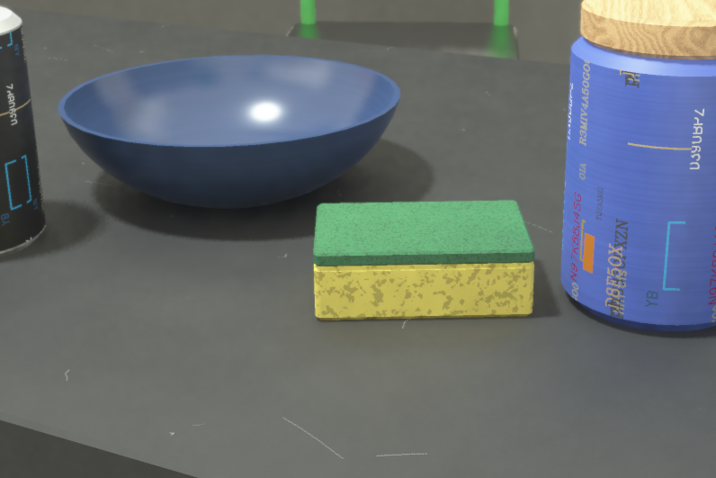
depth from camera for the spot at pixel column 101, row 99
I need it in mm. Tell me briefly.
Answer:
Somewhere near 669 mm.
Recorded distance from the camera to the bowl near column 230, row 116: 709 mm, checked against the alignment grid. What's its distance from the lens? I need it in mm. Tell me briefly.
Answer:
Based on your figure, 709 mm.
